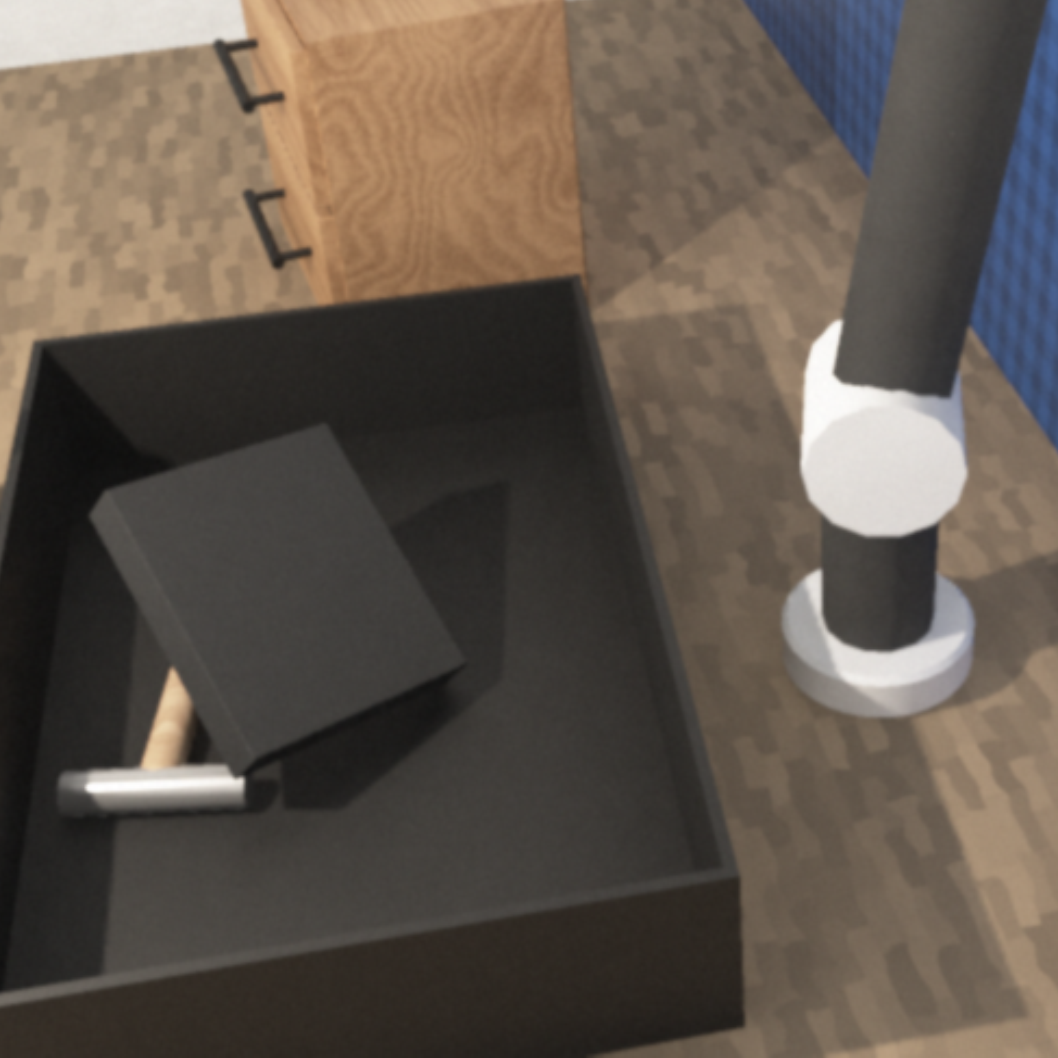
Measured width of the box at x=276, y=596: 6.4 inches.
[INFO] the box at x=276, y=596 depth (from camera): 44 inches
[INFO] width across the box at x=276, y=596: 6.4 inches
